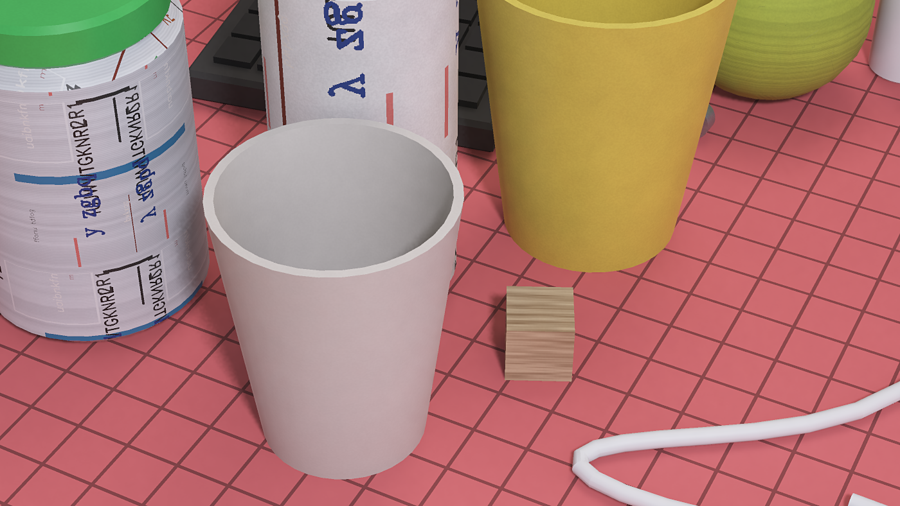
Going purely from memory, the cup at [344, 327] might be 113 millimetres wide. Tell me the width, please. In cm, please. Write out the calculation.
Depth ≈ 51.0 cm
Edges: (222, 278), (444, 315)
Size in the image = sqrt((444 - 222)^2 + (315 - 278)^2) = 225 px
Focal length ≈ 1730 px
True size = depth * size in the image / focal length = 51.0 * 225 / 1730 = 6.6 cm
